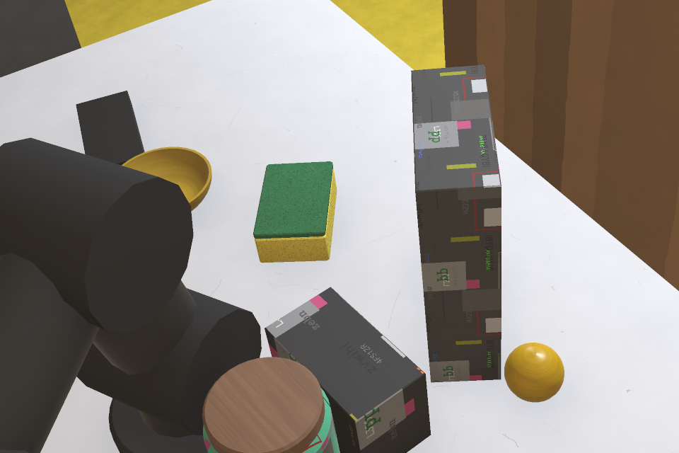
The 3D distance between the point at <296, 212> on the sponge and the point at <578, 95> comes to 57 centimeters.
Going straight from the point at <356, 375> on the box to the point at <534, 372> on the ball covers 14 centimeters.
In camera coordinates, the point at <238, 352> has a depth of 70 centimeters.
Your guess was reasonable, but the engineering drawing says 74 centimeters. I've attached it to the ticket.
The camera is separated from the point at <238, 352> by 74 centimeters.
